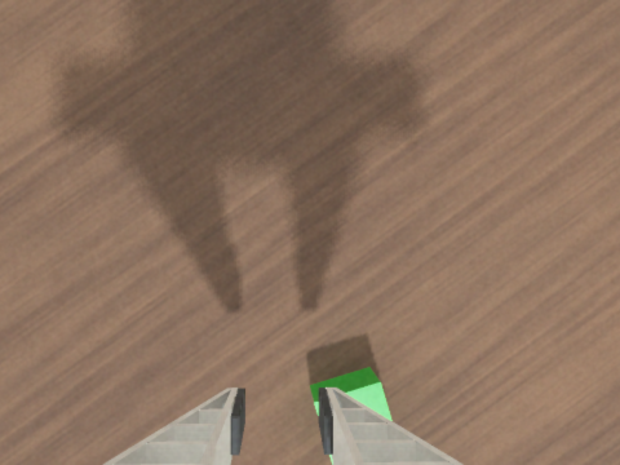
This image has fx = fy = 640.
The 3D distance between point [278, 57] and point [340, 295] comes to 3in.
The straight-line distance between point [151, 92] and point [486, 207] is 4in.
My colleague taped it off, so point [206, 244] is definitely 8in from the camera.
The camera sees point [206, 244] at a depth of 8in.
